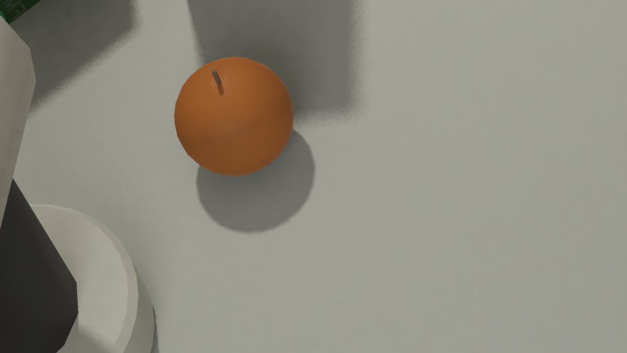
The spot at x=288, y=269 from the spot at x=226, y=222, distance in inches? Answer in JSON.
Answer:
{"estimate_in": 1.9}
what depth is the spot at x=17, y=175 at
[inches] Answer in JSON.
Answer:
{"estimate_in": 44.1}
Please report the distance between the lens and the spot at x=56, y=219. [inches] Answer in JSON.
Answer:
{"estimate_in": 41.3}
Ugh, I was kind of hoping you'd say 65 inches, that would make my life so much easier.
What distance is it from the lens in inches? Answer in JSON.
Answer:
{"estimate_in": 41.3}
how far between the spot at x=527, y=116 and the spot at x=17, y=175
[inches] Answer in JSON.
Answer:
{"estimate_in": 11.2}
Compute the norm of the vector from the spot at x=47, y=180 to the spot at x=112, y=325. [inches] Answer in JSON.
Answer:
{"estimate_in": 5.6}
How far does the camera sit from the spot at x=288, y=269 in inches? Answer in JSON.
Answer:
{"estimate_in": 40.9}
